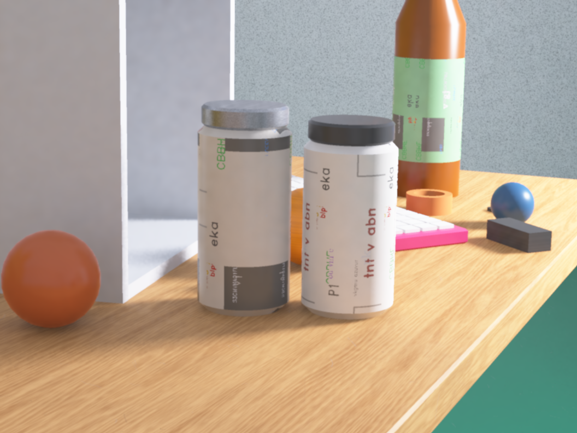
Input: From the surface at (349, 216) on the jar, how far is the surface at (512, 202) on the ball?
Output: 0.373 m
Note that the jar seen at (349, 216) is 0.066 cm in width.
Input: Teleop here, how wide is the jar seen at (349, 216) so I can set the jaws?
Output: Roughly 0.066 m. The 0.066 cm figure must have the wrong number or unit.
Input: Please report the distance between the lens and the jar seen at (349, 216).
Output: 0.904 m
